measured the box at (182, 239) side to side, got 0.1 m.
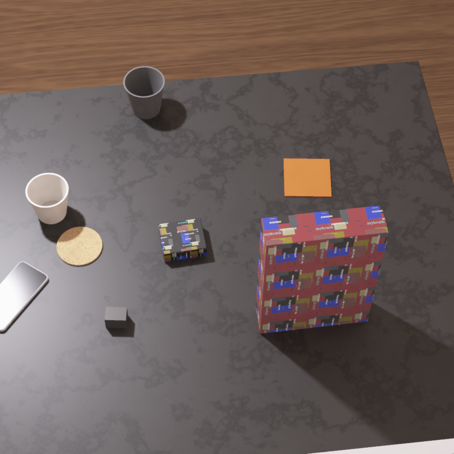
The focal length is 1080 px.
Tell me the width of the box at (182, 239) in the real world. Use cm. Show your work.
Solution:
True size = 10.0 cm (given)
Answer: 10.0 cm
